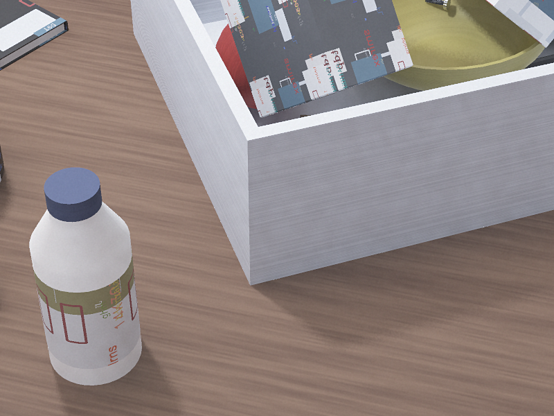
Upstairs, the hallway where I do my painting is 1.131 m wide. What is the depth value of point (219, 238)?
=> 0.837 m
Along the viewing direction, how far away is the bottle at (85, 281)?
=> 0.685 m
